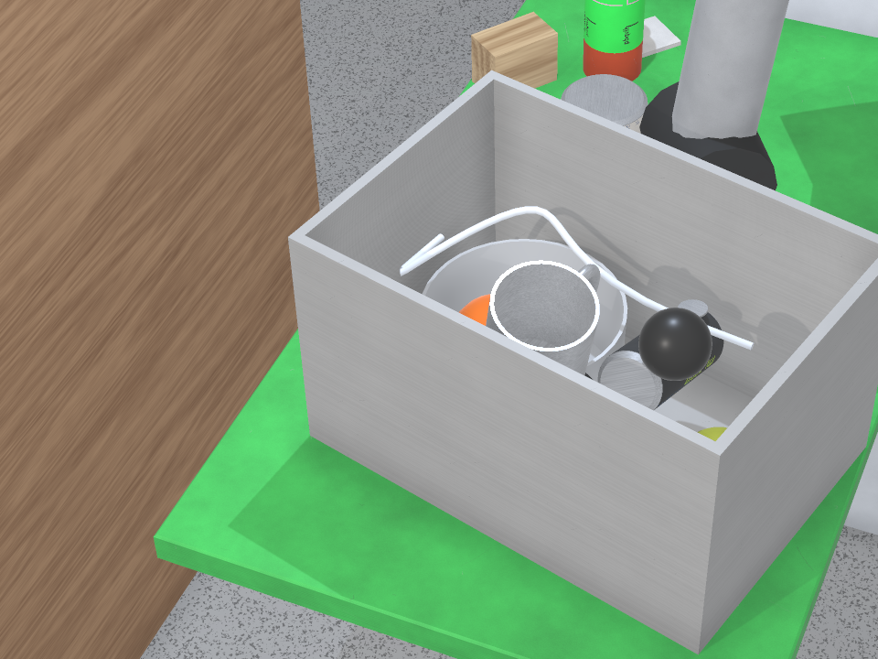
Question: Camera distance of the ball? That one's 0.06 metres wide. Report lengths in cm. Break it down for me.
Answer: Actual span = 6.0 cm (given)
Opposite edges: (638, 344), (712, 344)
Span in the image = 712 − 638 = 74 px
Focal length ≈ 1890 px
Distance from the camera = focal length × actual span ÷ span in the image = 1890 × 6.0 ÷ 74 = 153.2 cm
